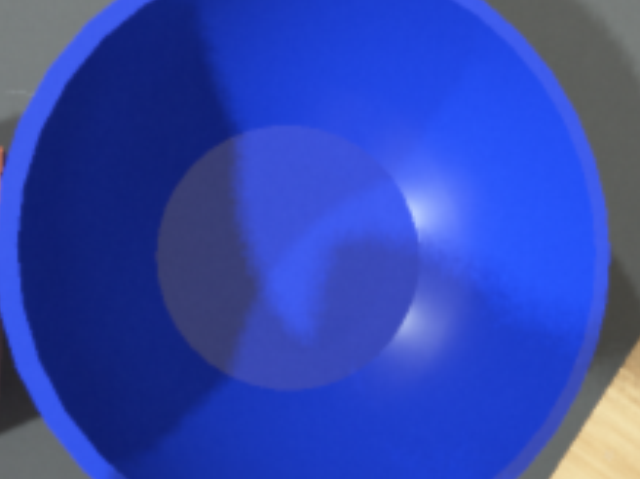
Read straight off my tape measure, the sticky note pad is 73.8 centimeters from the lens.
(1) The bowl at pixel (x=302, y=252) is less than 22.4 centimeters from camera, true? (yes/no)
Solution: Yes.
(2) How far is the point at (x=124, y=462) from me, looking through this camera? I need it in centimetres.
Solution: 13.7
